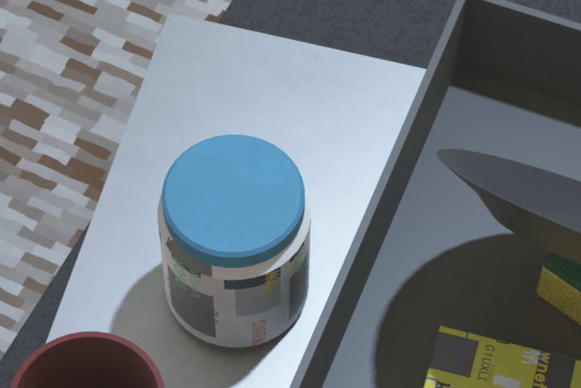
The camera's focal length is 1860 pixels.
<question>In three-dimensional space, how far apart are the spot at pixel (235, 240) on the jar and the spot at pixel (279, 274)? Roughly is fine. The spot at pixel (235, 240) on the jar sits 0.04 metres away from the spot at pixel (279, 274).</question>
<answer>0.04 metres.</answer>
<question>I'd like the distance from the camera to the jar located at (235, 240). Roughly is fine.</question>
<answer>~1.03 metres.</answer>
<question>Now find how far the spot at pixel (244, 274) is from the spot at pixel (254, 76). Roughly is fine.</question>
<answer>~0.22 metres.</answer>
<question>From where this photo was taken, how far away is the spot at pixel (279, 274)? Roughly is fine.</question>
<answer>~1.06 metres.</answer>
